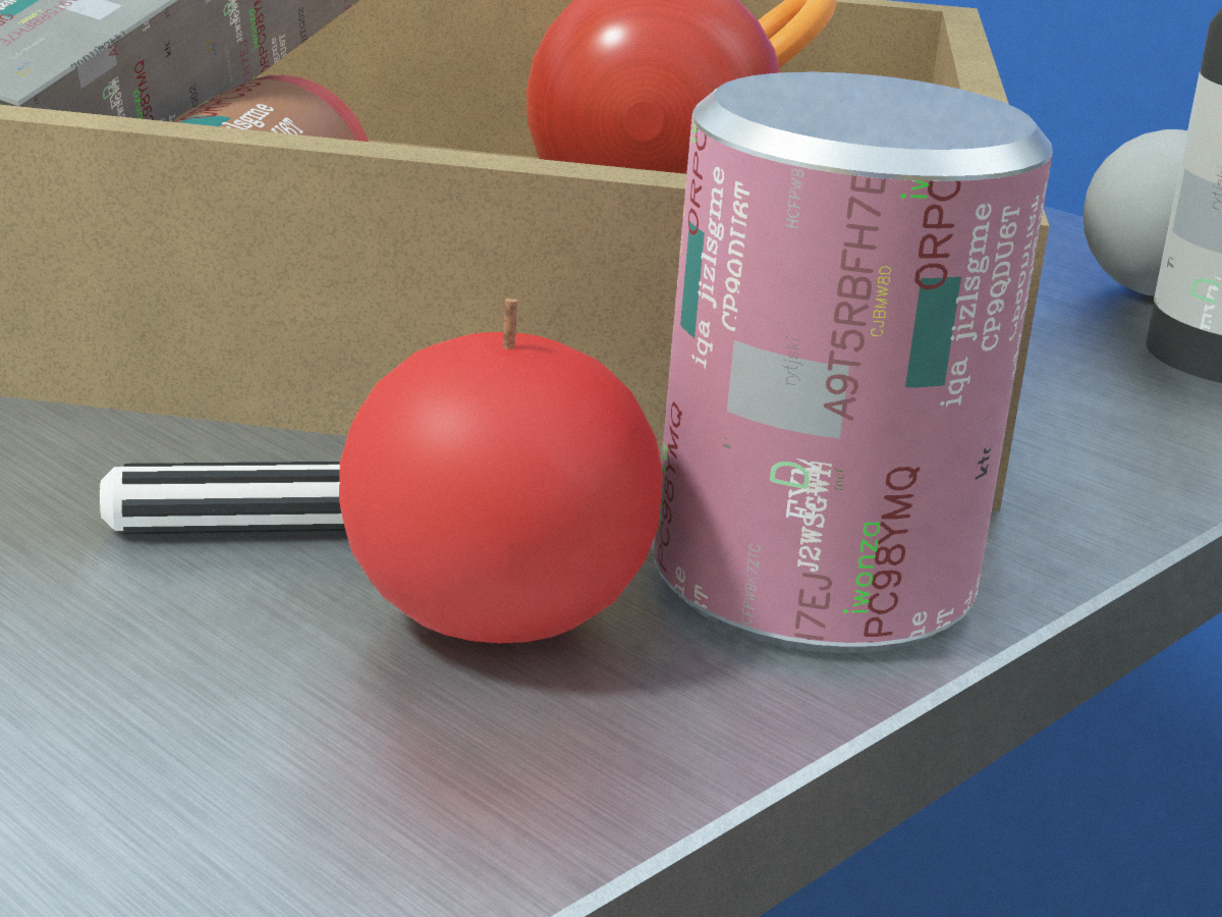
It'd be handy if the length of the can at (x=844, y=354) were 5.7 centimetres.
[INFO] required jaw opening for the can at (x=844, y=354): 7.1 centimetres
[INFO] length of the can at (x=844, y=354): 12.6 centimetres
